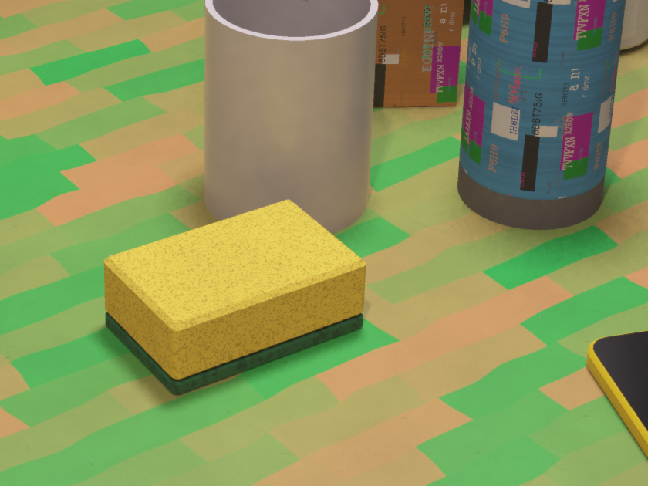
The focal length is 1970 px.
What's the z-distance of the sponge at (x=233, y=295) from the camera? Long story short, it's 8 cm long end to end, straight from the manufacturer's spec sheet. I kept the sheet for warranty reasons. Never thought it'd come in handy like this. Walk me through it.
True size ≈ 8.0 cm, as given
Edge pixels: (116, 334), (356, 254)
Size in the image = √((356 − 116)² + (334 − 254)²) = 253 px
Distance from the camera = focal length × true size / size in the image = 1970 × 8.0 / 253 = 62.3 cm
